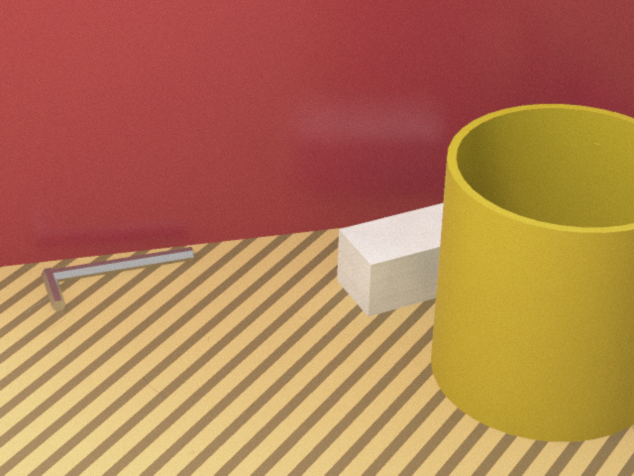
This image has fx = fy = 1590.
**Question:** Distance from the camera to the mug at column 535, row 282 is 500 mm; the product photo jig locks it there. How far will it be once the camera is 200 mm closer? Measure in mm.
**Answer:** 300 mm

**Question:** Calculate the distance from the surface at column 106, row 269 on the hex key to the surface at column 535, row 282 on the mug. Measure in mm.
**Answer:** 183 mm

